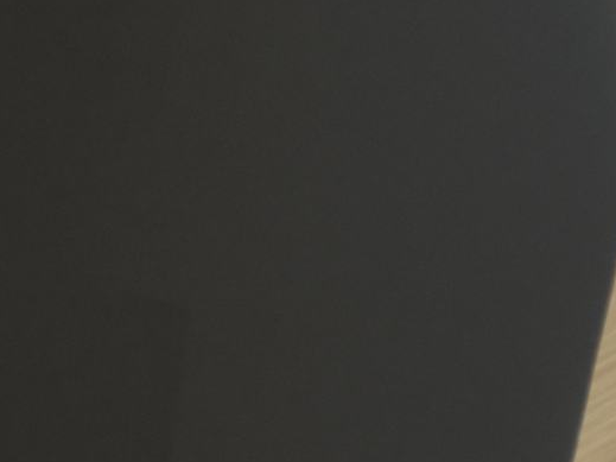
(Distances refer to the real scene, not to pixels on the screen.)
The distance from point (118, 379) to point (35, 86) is 1.1 inches.
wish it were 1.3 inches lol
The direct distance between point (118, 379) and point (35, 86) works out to 1.1 inches.
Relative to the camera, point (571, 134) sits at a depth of 11.7 inches.
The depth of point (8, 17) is 11.4 inches.
